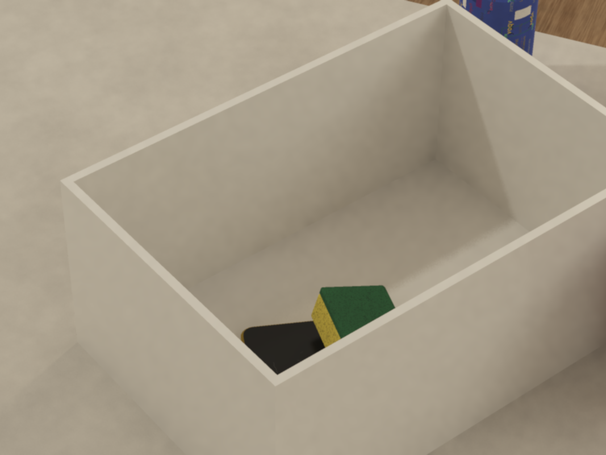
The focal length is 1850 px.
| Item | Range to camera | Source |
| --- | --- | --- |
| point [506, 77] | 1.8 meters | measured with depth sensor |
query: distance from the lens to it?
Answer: 1.8 meters
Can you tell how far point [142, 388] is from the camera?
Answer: ~1.68 meters
